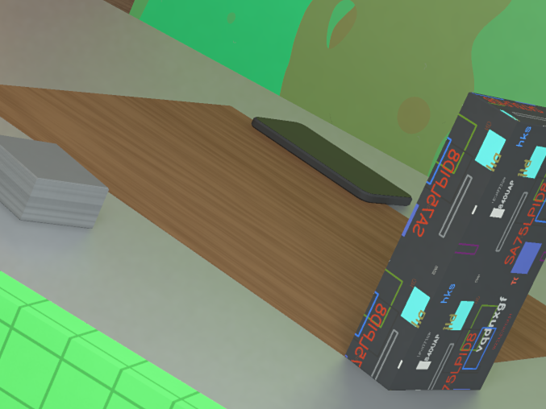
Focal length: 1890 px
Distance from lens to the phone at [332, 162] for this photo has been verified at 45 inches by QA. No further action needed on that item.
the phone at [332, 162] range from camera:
45 inches
